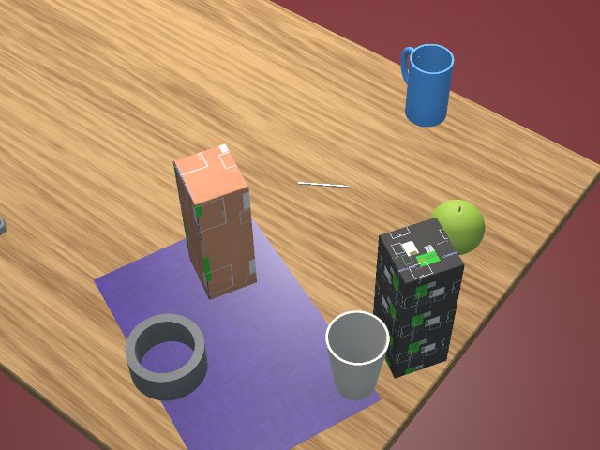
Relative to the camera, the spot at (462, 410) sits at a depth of 207.9 cm.
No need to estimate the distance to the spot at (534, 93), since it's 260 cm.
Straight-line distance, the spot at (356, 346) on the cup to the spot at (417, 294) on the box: 15.3 cm.
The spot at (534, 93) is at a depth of 260 cm.
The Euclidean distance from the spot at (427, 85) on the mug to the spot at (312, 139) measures 19 cm.
